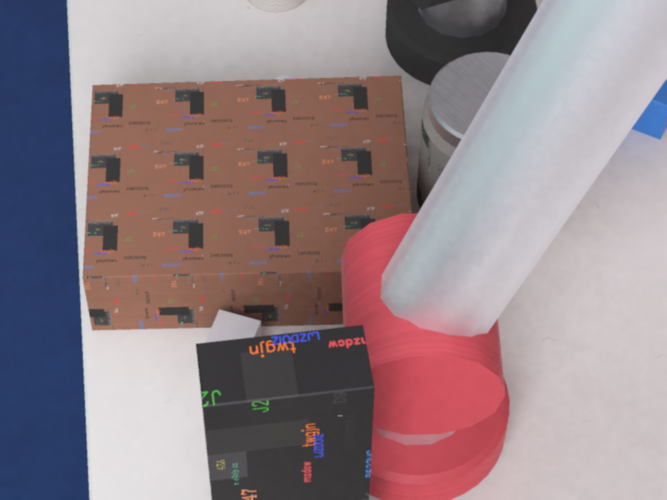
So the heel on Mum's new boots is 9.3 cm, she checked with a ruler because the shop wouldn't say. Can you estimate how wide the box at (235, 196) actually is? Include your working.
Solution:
Depth ≈ 116.2 cm
Endpoints: (86, 208), (410, 198)
Apparent size = √((410 - 86)² + (208 - 198)²) = 324 px
Focal length ≈ 1810 px
True size = depth × apparent size / focal length = 116.2 × 324 / 1810 = 20.8 cm
